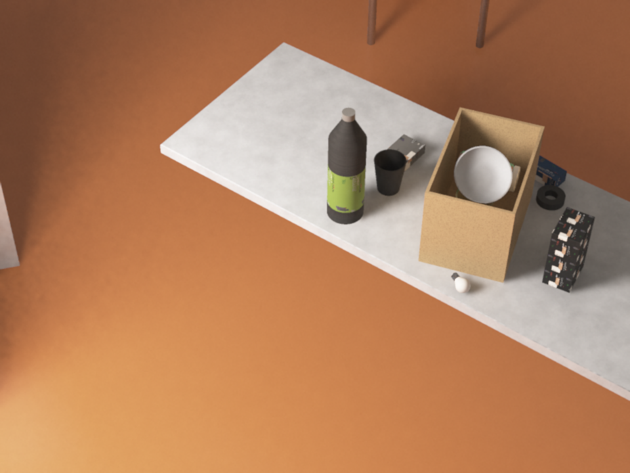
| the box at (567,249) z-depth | 2.81 metres |
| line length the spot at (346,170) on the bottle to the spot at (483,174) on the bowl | 0.31 metres |
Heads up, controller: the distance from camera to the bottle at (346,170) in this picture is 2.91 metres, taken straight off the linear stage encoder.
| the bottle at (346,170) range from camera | 2.91 metres |
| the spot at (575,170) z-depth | 4.07 metres |
